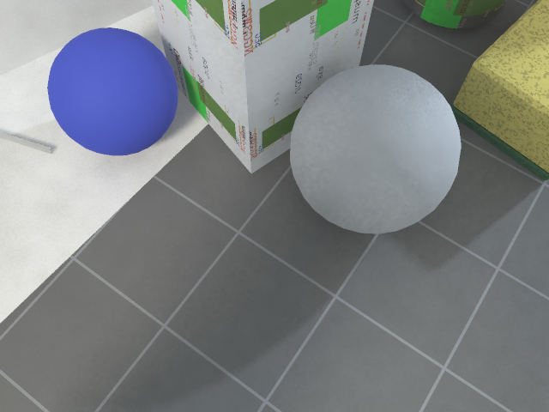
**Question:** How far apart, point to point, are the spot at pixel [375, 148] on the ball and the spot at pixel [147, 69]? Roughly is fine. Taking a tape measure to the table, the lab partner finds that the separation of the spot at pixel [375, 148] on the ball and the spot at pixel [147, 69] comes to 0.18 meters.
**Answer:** 0.18 meters.

